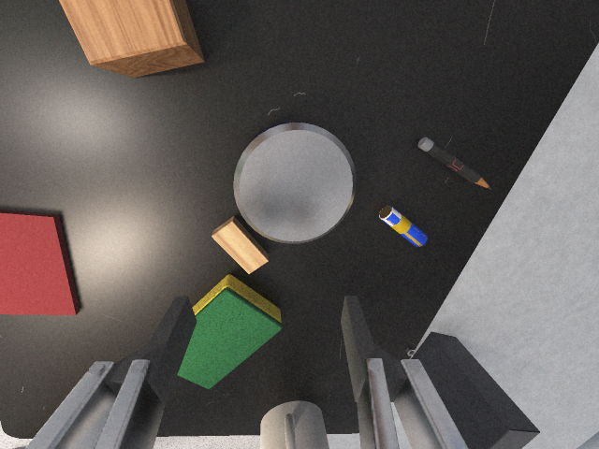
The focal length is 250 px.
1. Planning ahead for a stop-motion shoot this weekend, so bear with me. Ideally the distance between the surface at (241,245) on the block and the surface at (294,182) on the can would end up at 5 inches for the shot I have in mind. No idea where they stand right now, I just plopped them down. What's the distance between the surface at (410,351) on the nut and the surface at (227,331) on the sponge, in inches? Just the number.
9
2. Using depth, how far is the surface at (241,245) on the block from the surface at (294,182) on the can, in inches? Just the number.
3
